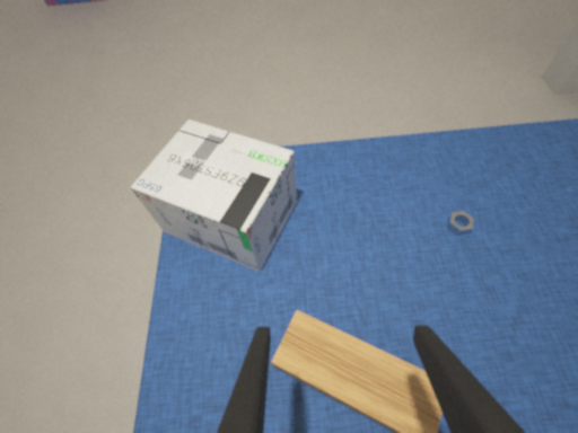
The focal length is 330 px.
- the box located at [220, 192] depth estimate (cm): 25
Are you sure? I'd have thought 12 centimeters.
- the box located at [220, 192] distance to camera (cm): 25
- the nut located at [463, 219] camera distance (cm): 31
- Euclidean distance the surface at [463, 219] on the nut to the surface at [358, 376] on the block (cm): 18
